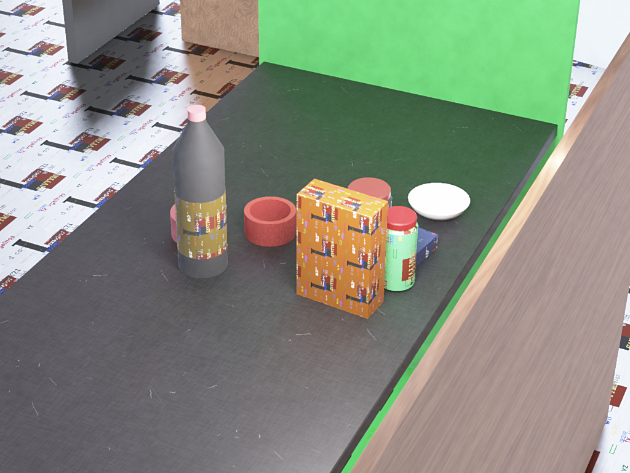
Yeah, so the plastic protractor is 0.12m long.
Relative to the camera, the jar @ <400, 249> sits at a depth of 2.3m.
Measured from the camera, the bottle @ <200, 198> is 2.29m away.
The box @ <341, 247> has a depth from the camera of 2.24m.
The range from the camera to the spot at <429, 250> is 2.45m.
